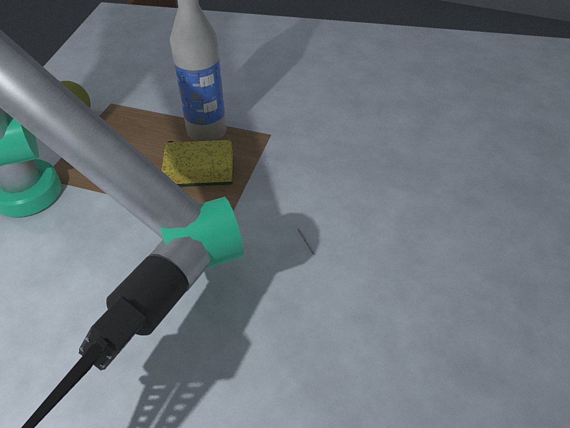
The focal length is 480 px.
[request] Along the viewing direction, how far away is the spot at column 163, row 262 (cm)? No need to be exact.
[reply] Roughly 53 centimeters.
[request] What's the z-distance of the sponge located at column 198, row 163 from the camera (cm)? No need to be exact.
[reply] Roughly 79 centimeters.
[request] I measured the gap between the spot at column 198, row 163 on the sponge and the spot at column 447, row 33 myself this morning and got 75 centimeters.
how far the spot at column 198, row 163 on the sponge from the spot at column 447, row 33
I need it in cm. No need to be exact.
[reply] According to the information above, 75 centimeters.
